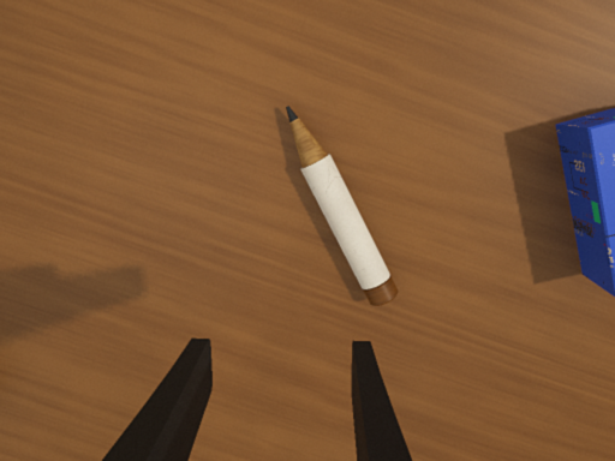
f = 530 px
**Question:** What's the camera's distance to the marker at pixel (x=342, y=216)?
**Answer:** 23.9 cm

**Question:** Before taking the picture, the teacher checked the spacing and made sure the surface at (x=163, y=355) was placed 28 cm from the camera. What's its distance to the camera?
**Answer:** 28 cm

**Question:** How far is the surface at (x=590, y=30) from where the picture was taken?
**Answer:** 23.3 cm

